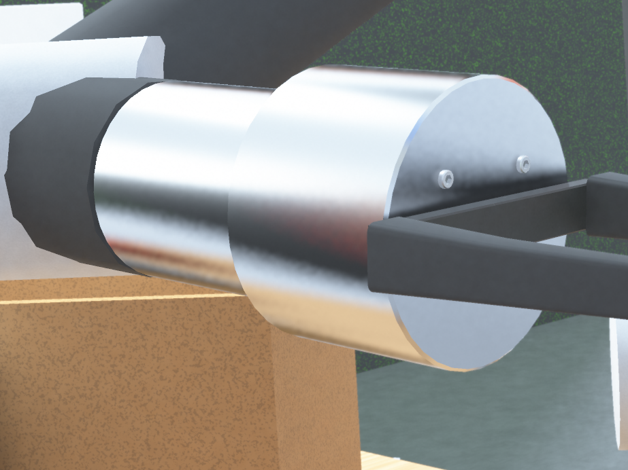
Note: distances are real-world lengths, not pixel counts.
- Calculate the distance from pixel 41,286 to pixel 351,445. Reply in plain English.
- Looks like 25.8 centimetres.
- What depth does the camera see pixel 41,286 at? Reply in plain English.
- Pixel 41,286 sits about 120.3 centimetres away.
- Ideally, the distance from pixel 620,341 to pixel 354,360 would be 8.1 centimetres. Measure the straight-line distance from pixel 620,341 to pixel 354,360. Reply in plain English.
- Looks like 43.5 centimetres.
